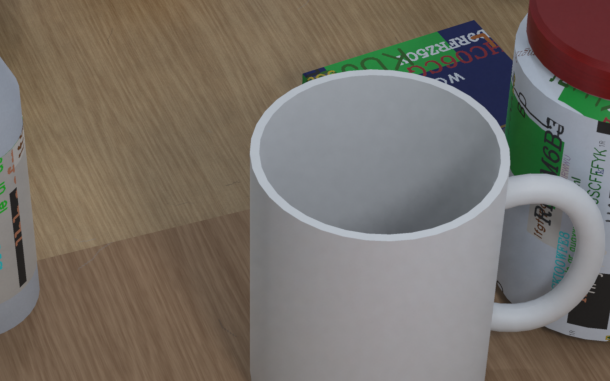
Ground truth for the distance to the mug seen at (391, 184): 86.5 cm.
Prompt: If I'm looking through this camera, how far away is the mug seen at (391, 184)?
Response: 86.5 cm.

